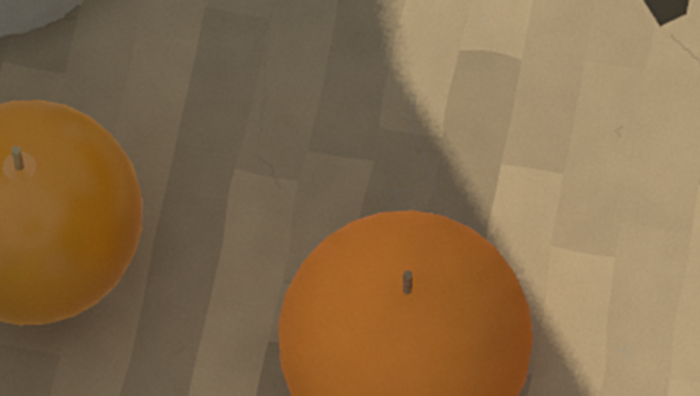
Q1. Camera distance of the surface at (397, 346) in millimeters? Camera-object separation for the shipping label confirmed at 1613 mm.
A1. Close to 828 mm.

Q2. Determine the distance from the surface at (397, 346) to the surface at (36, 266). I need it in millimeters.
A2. Looks like 102 mm.

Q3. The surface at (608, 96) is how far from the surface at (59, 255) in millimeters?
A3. 178 mm or so.

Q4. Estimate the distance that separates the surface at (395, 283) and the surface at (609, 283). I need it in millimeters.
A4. My estimate is 94 mm.

